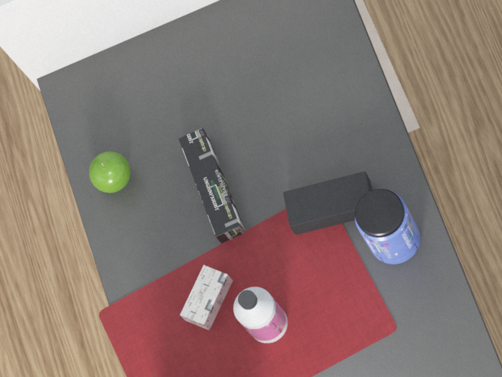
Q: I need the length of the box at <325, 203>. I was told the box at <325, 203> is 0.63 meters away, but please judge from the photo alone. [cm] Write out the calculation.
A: Distance from the camera ≈ 328.0 cm
Edges: (287, 214), (363, 194)
Size in the image = √((363 − 287)² + (214 − 194)²) = 79 px
Focal length ≈ 1940 px
Physical size = distance from the camera × size in the image / focal length = 328.0 × 79 / 1940 = 13.4 cm
